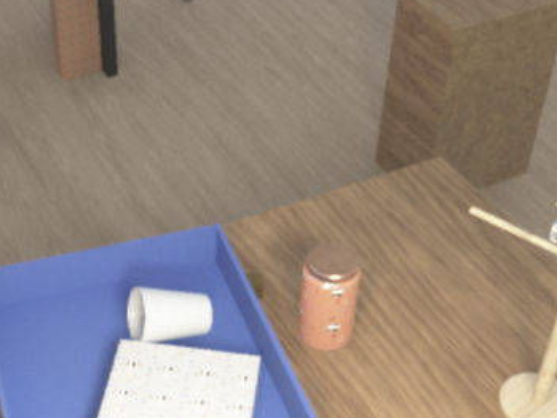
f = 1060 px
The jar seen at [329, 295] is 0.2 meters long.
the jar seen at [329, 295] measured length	0.2 meters
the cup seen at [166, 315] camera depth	1.88 meters
